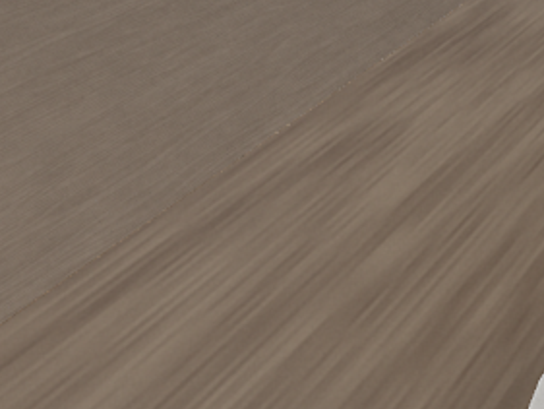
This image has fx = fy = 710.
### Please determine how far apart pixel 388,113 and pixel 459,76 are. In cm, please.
5.5

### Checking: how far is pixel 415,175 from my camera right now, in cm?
30.8

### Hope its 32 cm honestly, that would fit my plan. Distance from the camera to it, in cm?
30.8

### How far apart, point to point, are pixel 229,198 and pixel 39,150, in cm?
155.6

